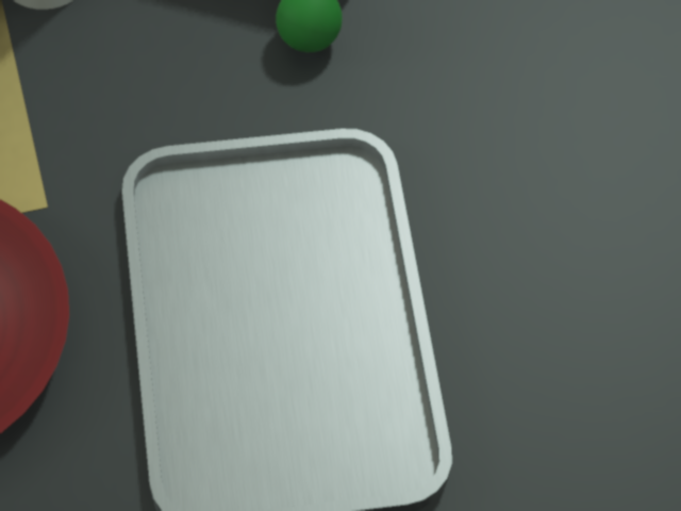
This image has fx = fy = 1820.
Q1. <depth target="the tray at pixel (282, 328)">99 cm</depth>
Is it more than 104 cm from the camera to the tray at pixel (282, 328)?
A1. no

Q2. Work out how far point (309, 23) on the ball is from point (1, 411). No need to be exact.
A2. 29 cm

